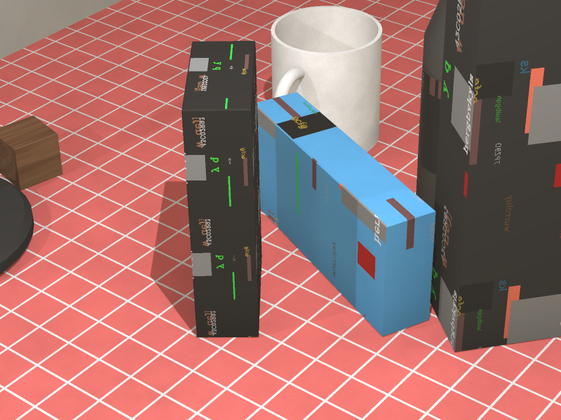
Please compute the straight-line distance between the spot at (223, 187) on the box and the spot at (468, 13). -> Approximately 17.8 cm.
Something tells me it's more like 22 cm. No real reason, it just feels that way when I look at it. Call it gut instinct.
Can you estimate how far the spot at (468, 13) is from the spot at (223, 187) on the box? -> Roughly 17.8 cm in a straight line.
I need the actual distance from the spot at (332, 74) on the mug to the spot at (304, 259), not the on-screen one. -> They're about 15.5 cm apart.
